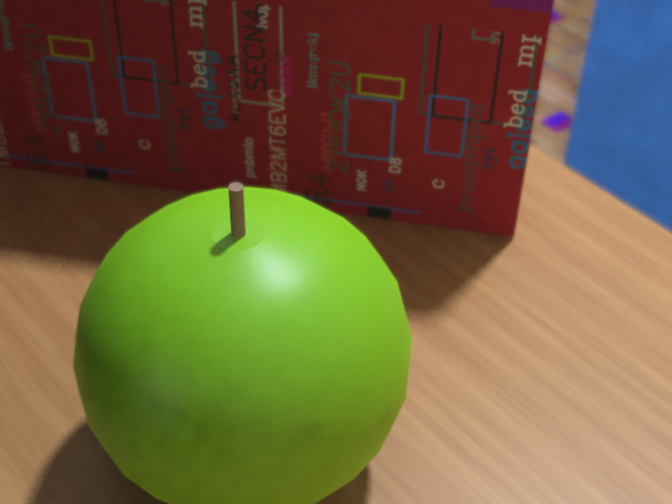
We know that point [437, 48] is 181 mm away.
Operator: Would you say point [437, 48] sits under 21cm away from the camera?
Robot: Yes
